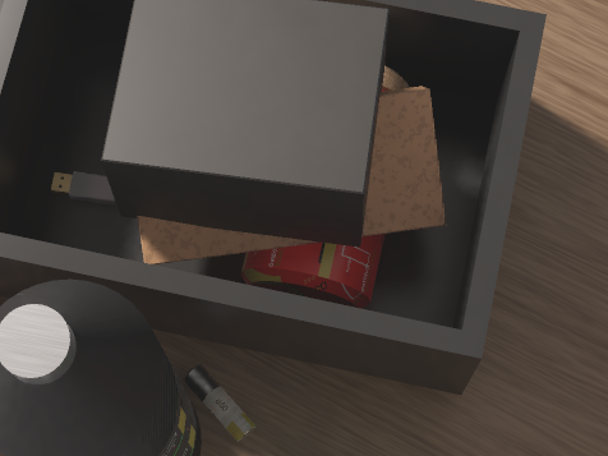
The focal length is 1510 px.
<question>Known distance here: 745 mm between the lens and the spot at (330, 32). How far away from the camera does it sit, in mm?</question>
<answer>745</answer>
